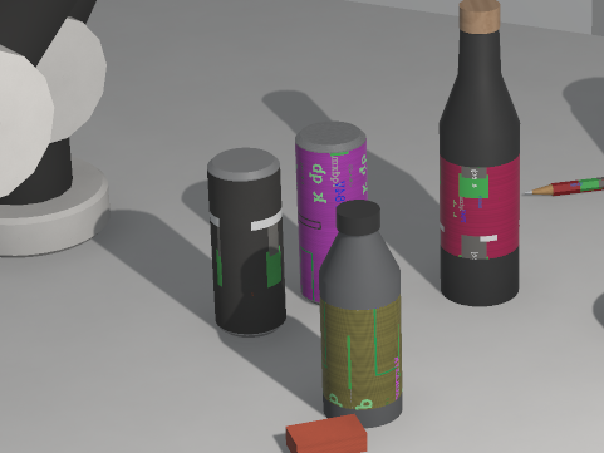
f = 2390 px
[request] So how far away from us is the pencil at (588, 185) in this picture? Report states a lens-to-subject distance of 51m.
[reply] 51m can't be right. It looks like about 1.98m.
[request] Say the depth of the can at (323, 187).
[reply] 1.76m.
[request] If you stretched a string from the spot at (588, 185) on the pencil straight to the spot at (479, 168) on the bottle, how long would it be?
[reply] 0.25m.
